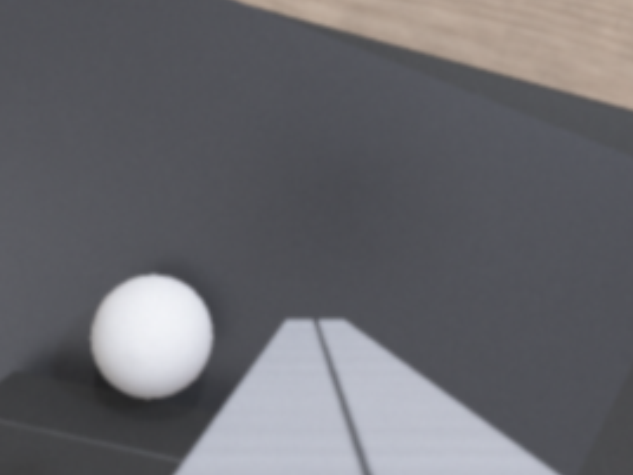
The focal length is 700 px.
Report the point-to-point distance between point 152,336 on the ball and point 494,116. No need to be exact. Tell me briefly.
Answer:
Close to 5 in.
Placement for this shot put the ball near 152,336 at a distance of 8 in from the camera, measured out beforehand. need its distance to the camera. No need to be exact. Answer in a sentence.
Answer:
You said it's 8 in.
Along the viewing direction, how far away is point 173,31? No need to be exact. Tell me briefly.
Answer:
Depth: 9 in.
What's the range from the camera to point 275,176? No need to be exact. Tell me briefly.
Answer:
9 in.
